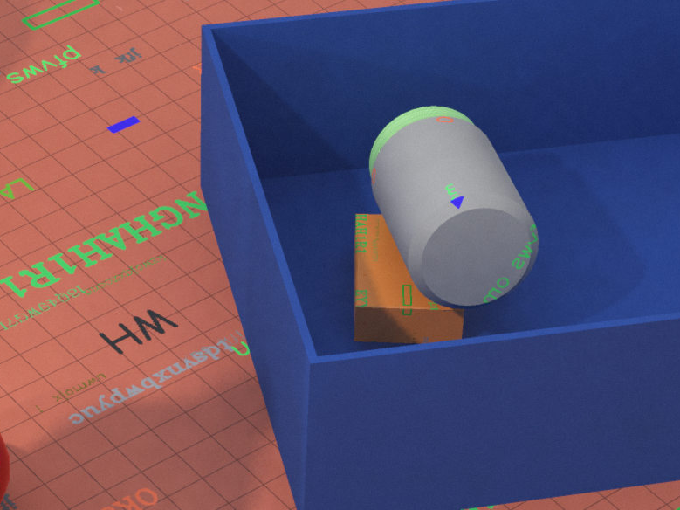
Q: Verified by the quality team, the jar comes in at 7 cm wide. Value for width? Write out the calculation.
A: True span ≈ 7.0 cm, as given
Answer: 7.0 cm
